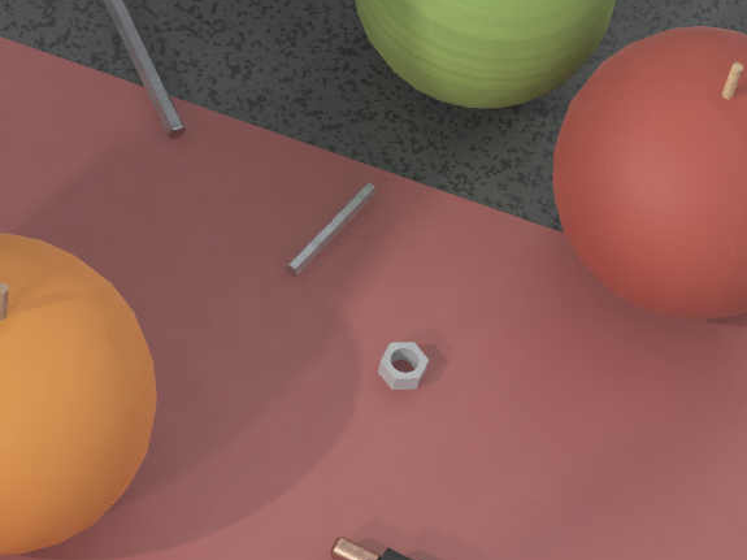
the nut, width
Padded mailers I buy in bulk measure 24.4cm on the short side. 1cm.
